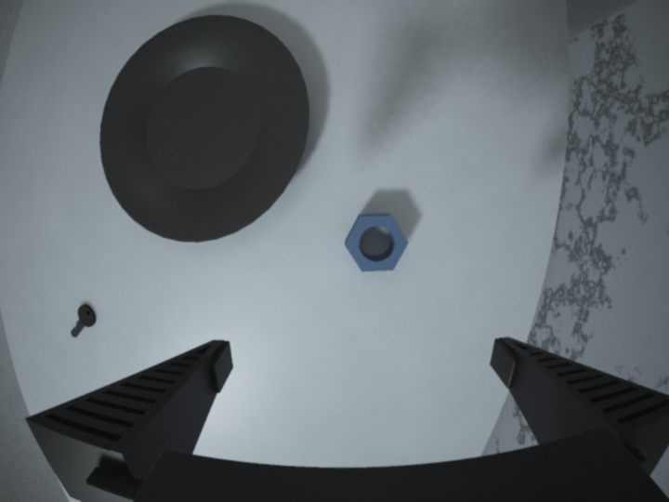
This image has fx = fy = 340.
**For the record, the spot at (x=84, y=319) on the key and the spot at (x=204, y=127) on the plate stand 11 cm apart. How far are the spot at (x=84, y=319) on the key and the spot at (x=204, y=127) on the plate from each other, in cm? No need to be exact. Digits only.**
11

